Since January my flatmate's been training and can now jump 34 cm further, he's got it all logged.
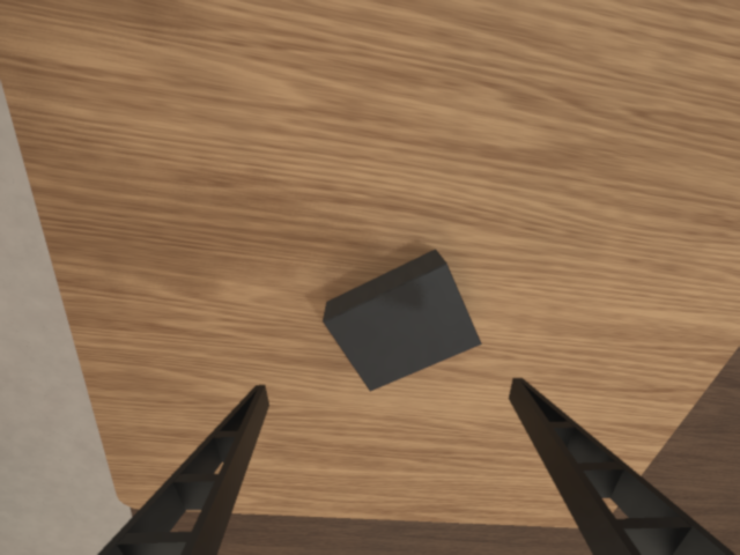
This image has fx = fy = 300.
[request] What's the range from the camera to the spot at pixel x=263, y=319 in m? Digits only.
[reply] 0.193
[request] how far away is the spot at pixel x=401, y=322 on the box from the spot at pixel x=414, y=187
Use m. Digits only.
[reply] 0.075
